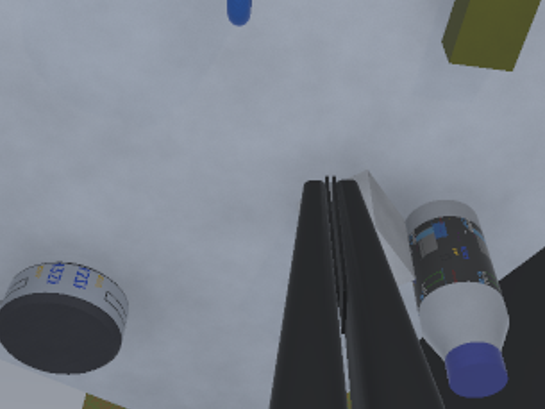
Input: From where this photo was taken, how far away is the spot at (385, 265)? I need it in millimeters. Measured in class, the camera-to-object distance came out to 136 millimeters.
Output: 136 millimeters
